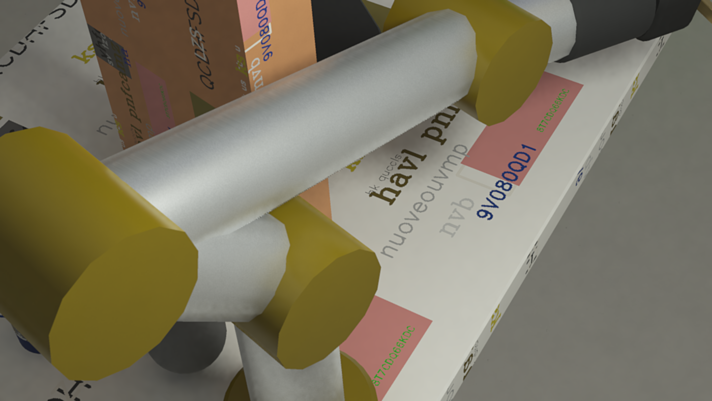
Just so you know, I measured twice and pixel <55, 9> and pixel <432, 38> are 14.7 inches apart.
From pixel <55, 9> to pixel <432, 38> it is 14.7 inches.
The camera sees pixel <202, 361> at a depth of 23.6 inches.
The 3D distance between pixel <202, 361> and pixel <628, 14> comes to 11.1 inches.
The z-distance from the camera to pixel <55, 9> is 32.2 inches.
